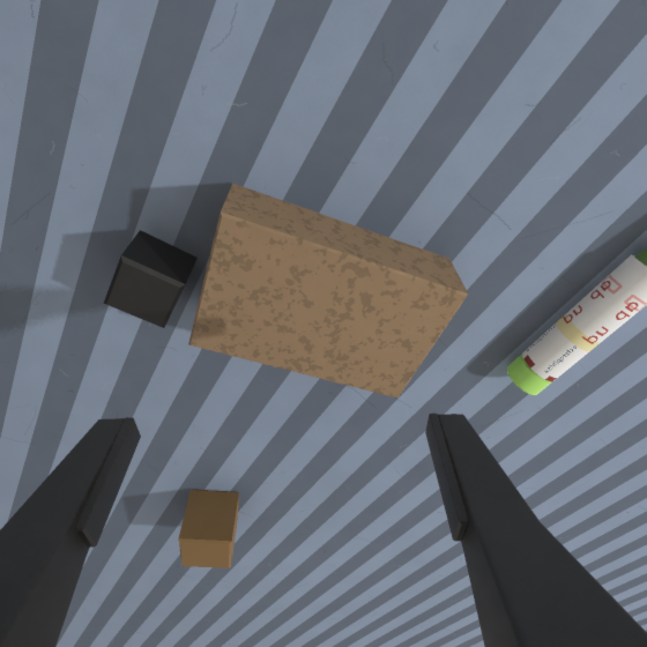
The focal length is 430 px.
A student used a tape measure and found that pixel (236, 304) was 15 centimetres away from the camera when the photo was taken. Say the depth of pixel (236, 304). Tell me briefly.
15 centimetres from the camera.
